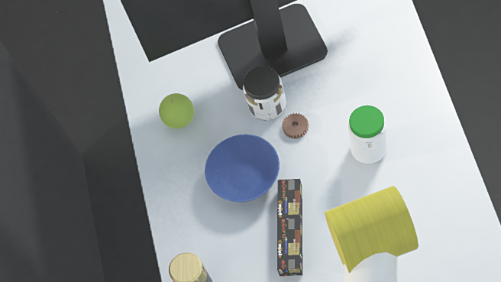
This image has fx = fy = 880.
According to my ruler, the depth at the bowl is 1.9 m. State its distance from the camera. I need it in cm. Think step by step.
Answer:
Distance = 190.0 cm (as stated)
Answer: 190.0 cm
